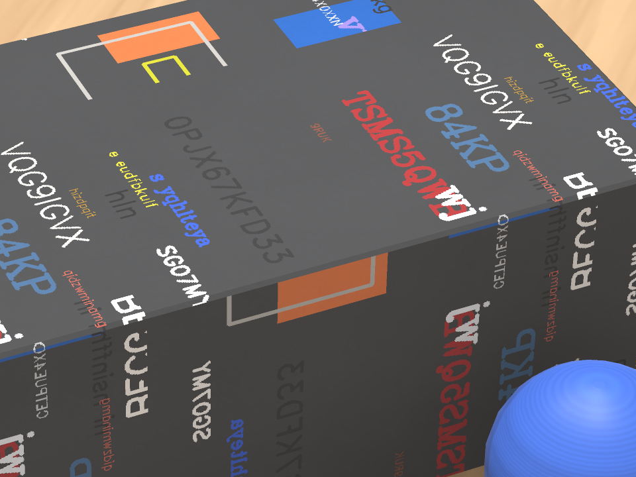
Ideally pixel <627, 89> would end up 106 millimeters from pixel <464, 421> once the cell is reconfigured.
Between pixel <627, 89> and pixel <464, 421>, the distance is 152 millimeters.
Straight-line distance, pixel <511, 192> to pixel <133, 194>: 75 millimeters.
